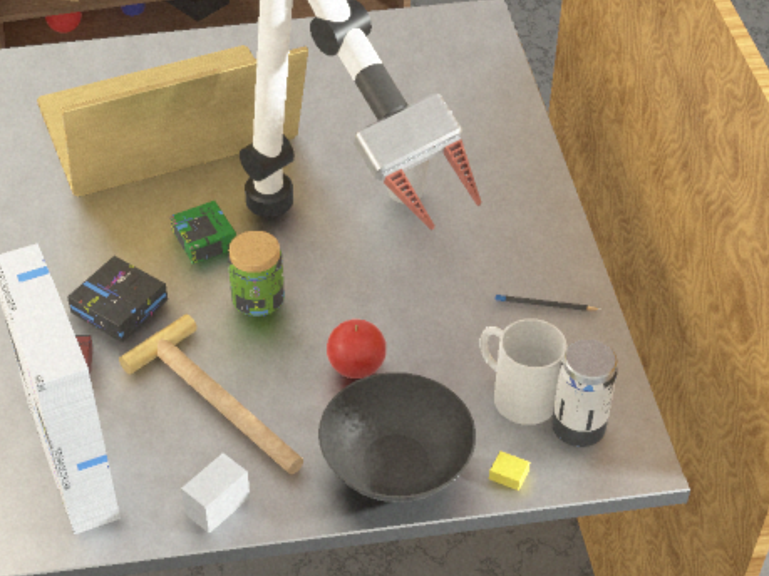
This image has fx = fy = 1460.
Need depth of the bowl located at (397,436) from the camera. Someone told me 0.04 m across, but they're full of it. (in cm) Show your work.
Physical size ≈ 18.8 cm
Edge pixels: (319, 437), (474, 437)
Apparent size = 474 − 319 = 155 px
Distance from the camera = focal length × physical size ÷ apparent size = 1460 × 18.8 ÷ 155 = 177.1 cm
